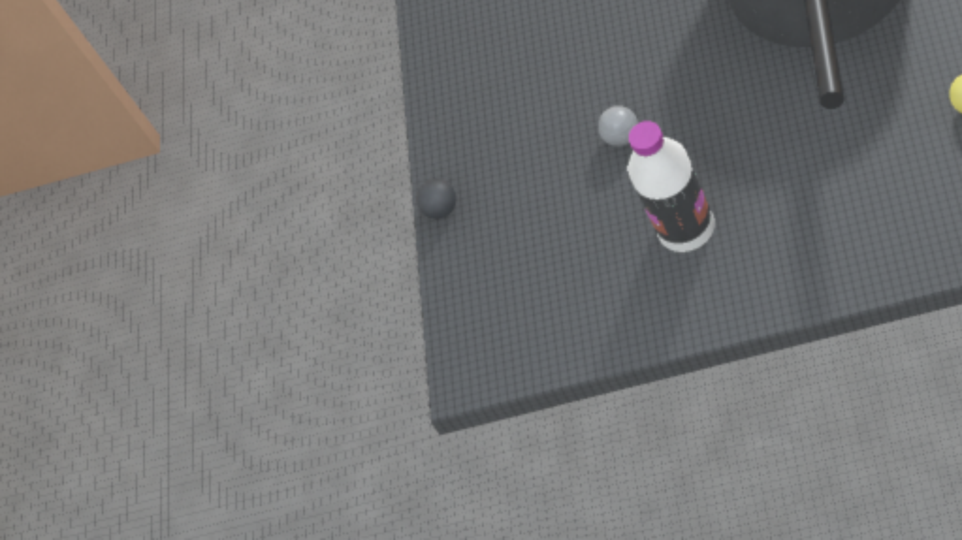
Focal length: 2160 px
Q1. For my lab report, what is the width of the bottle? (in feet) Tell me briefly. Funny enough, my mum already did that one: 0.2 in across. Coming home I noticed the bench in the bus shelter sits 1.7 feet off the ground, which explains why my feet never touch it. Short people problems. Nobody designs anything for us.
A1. I think there's been a mix-up: it looks like 0.2 feet, not 0.2 in.

